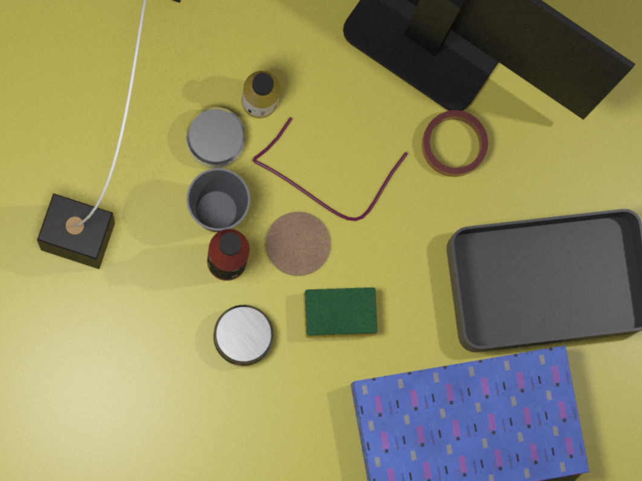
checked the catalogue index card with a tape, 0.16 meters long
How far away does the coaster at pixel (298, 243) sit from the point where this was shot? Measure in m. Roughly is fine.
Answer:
3 meters
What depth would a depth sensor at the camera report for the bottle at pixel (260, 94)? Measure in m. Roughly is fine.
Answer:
2.9 meters
